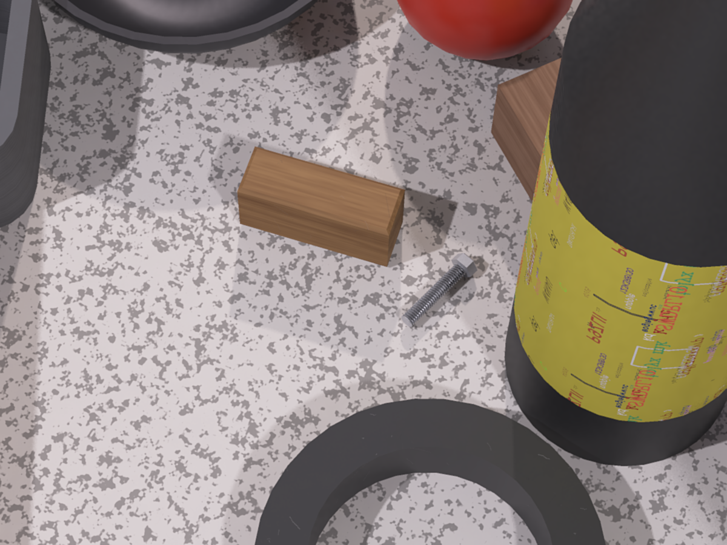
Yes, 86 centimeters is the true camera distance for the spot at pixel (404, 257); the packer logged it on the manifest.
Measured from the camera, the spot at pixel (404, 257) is 86 centimeters away.
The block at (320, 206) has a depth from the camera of 83.3 centimeters.
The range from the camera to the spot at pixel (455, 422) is 79.6 centimeters.
